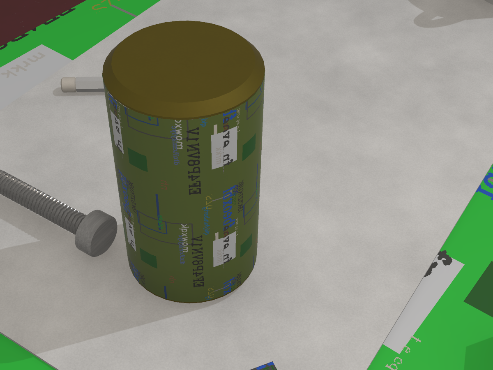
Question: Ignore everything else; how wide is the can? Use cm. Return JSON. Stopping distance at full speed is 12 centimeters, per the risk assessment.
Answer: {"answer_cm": 6.3}

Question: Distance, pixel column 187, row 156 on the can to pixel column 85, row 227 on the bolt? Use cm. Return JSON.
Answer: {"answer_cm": 10.1}

